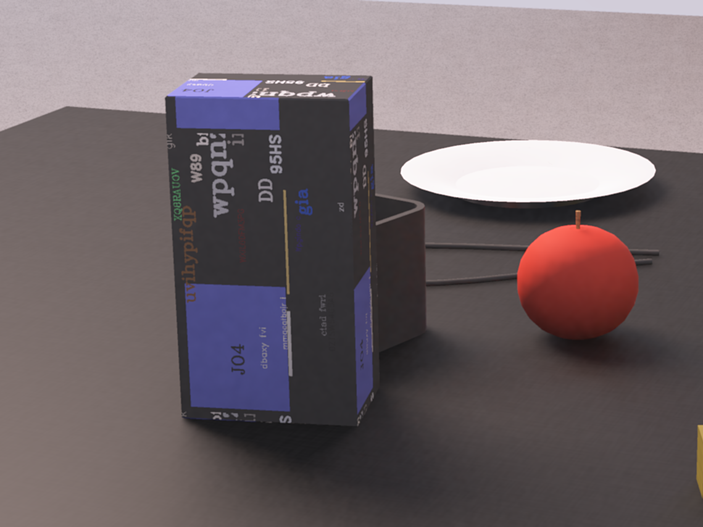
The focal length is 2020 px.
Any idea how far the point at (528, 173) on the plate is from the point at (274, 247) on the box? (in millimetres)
Roughly 531 mm in a straight line.
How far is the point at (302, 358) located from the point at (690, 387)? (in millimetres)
approx 210 mm
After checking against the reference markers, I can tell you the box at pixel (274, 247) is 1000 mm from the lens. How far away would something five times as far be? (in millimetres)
That would be 5000 mm.
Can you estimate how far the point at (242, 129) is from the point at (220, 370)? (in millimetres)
It comes to 127 mm.
